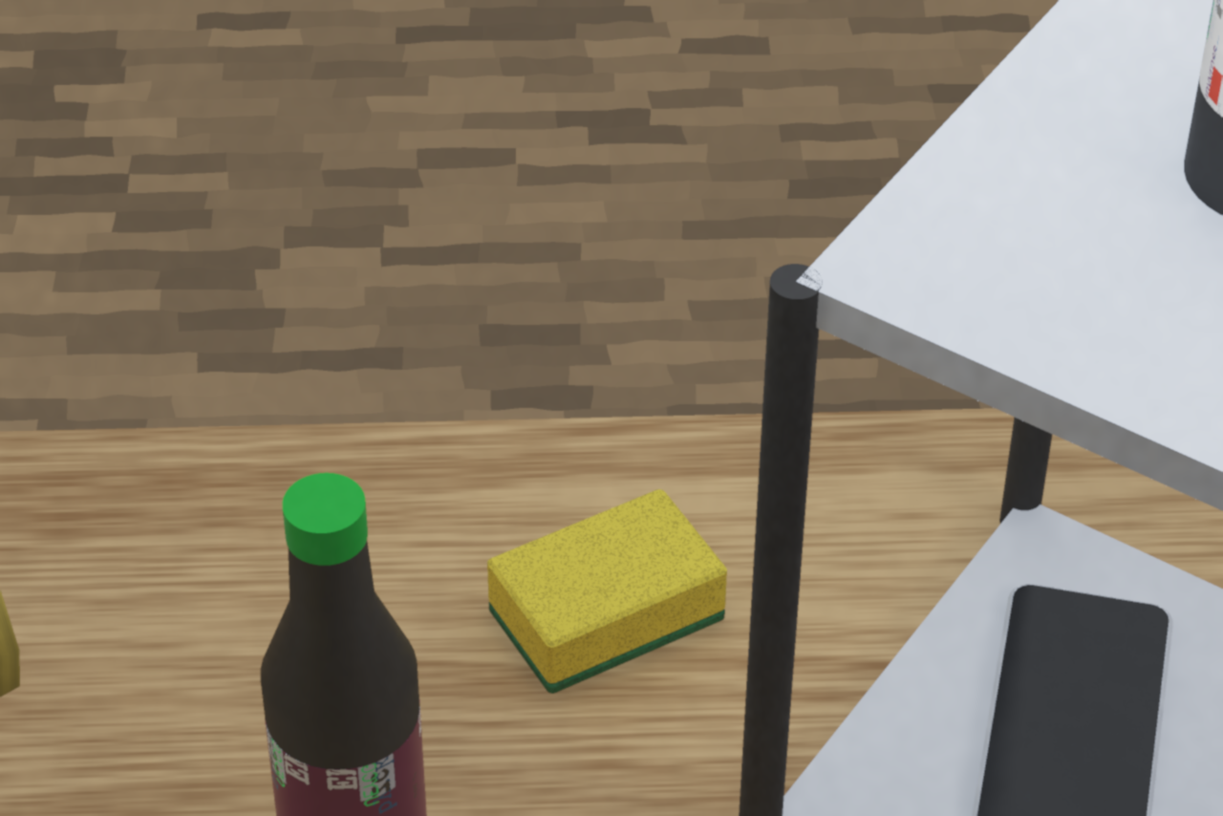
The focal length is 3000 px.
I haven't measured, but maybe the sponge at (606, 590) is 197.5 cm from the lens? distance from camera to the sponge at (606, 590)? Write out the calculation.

Real size ≈ 6.6 cm
Opposite edges: (578, 522), (637, 657)
Apparent size = √((637 - 578)² + (657 - 522)²) = 147 px
Depth = focal length × real size / apparent size = 3000 × 6.6 / 147 = 134.7 cm
